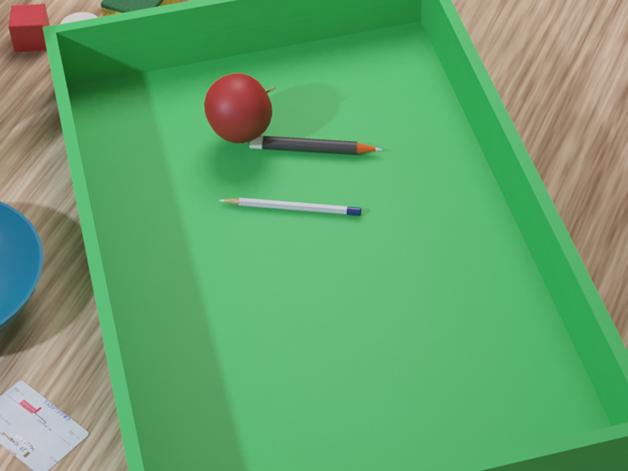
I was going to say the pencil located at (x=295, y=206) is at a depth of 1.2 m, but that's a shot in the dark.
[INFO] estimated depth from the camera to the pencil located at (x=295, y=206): 1.345 m
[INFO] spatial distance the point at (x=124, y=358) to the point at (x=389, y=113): 0.382 m
